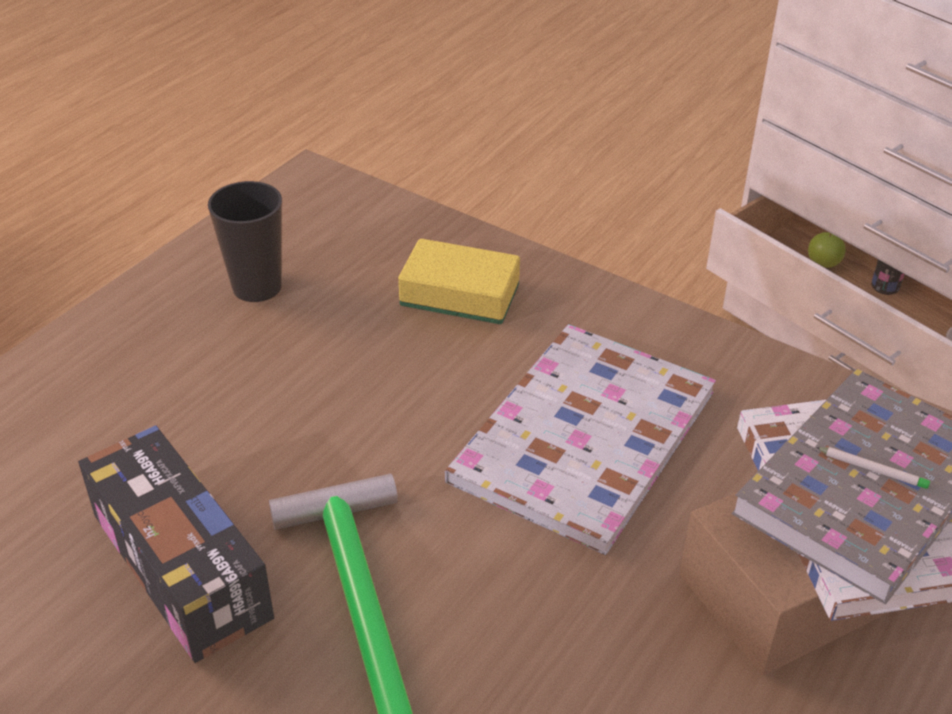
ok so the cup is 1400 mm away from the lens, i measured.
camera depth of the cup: 1400 mm
